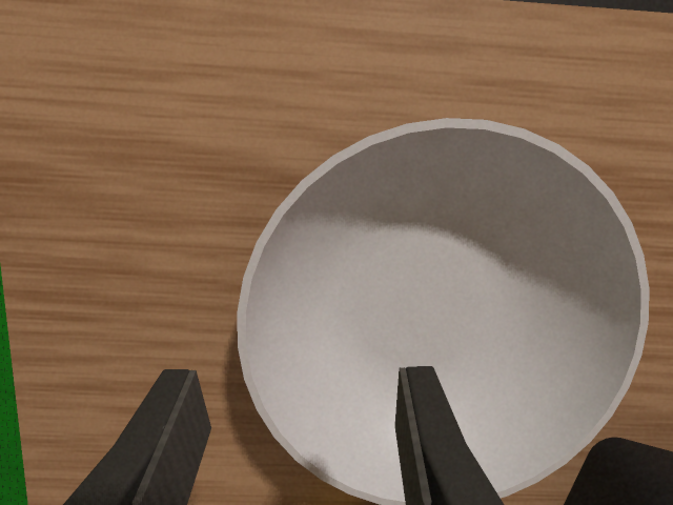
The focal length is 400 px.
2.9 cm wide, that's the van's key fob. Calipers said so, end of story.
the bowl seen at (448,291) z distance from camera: 17.6 cm
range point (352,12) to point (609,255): 13.4 cm
